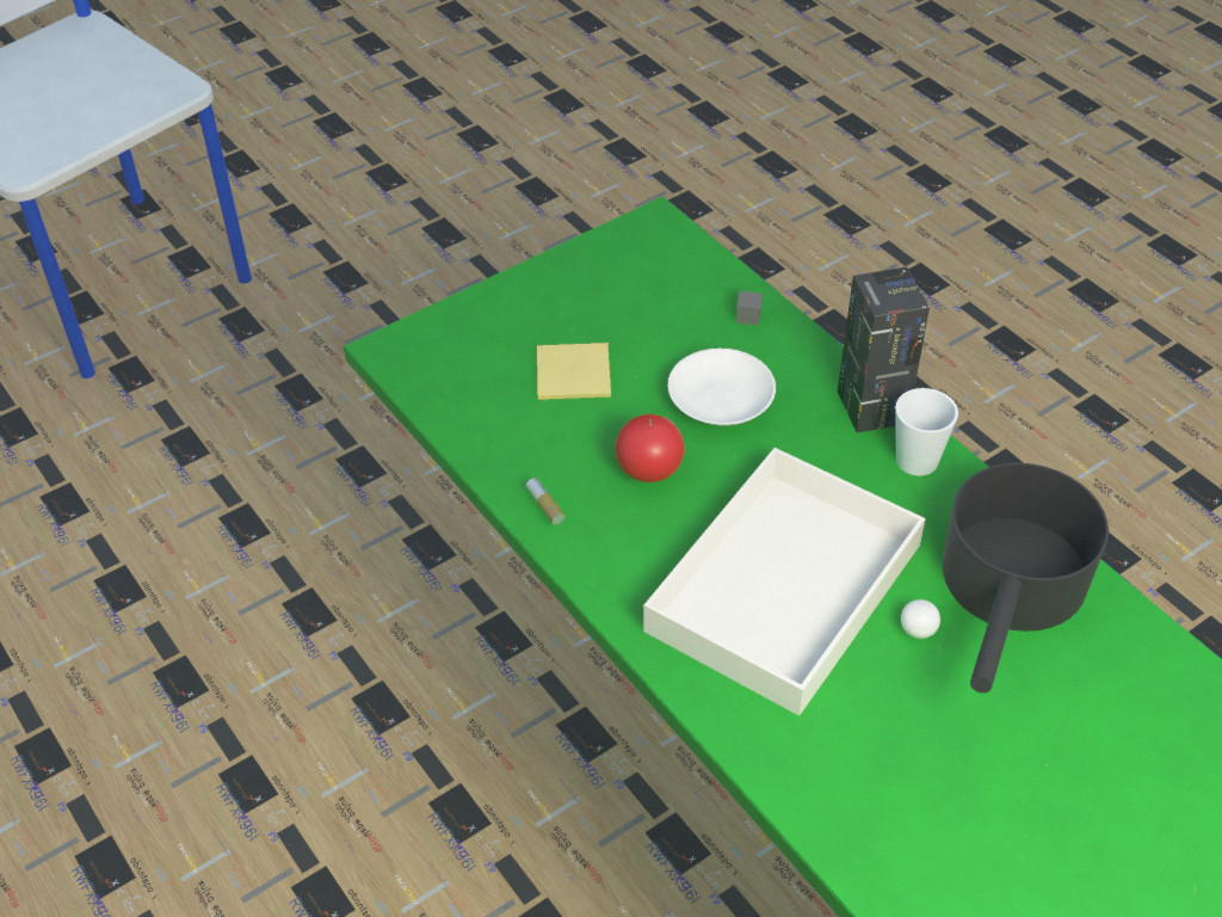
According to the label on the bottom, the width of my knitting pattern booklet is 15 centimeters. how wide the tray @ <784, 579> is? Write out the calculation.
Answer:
Depth ≈ 177.7 cm
Endpoints: (712, 524), (860, 628)
Span in the image = √((860 − 712)² + (628 − 524)²) = 181 px
Focal length ≈ 1590 px
Real span = depth × span in the image ÷ focal length = 177.7 × 181 ÷ 1590 = 20.2 cm
